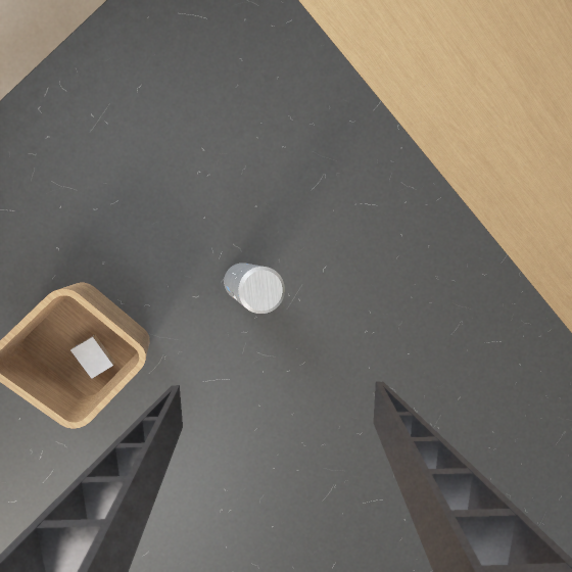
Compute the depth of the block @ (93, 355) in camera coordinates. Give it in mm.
Around 488 mm.

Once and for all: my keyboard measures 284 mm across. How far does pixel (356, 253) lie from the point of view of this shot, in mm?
Around 600 mm.

